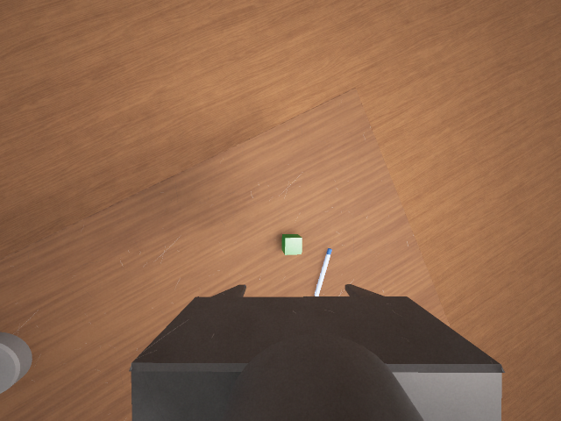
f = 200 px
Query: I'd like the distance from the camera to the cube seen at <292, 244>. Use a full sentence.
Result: The z-distance from the camera to the cube seen at <292, 244> is 13.3 inches.
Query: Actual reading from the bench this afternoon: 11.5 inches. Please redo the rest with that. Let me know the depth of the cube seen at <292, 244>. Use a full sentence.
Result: Seen from the camera, the cube seen at <292, 244> lies at a depth of 11.5 inches.
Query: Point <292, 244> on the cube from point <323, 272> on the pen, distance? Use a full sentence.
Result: As the crow flies, point <292, 244> on the cube to point <323, 272> on the pen is 3.2 inches.
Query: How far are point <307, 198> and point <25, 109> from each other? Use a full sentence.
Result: A straight line from point <307, 198> to point <25, 109> would be 43.1 inches long.
